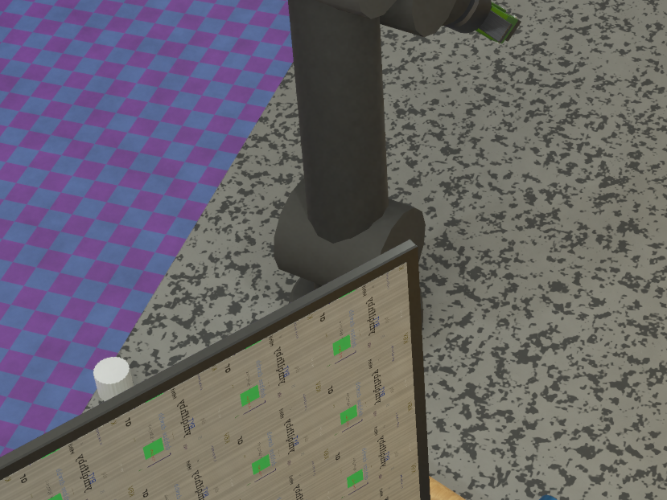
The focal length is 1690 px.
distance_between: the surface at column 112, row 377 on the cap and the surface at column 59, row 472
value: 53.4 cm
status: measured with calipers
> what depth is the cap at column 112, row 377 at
138.3 cm
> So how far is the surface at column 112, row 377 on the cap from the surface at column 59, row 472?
53.4 cm
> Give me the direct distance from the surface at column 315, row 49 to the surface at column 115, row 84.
150.6 cm
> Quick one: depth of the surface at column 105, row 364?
139.4 cm
